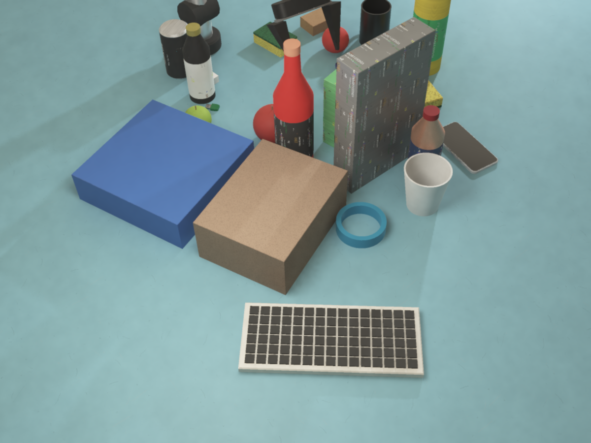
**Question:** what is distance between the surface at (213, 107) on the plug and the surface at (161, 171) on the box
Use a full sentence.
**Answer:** From the surface at (213, 107) on the plug to the surface at (161, 171) on the box it is 0.27 m.

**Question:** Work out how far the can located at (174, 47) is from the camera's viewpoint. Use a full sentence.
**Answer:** Measured from the camera, the can located at (174, 47) is 1.65 m away.

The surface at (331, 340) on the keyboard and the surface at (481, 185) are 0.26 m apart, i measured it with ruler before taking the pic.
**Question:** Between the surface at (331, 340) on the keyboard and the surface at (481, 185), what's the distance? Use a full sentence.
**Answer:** As the crow flies, the surface at (331, 340) on the keyboard to the surface at (481, 185) is 0.26 m.

